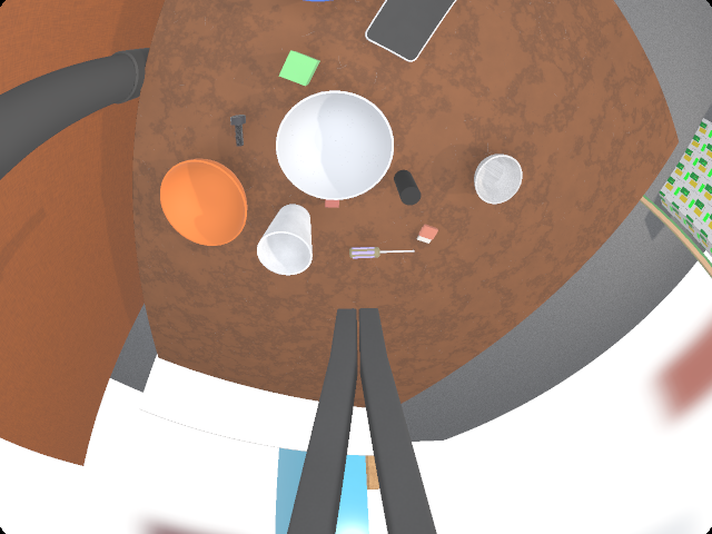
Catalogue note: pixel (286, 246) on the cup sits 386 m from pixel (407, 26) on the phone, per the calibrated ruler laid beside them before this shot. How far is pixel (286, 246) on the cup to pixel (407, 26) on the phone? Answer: About 386 millimetres, going by the photo. Is 386 m a typo?
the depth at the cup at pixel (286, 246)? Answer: 452 millimetres.
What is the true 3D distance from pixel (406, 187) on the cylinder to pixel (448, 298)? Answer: 352 millimetres.
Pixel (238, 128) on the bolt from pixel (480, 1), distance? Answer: 392 millimetres.
